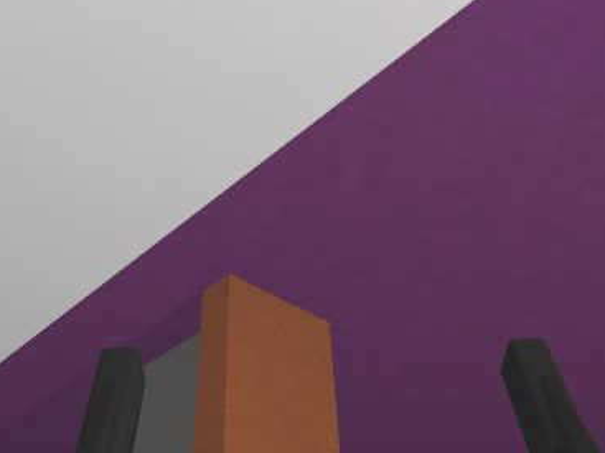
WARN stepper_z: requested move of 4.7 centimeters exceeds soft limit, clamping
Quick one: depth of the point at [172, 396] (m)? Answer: Approx. 2.298 m
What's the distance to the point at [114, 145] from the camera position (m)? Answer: Approx. 0.414 m
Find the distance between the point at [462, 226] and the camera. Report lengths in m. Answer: Approx. 1.952 m
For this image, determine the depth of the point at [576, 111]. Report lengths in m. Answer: Approx. 1.617 m
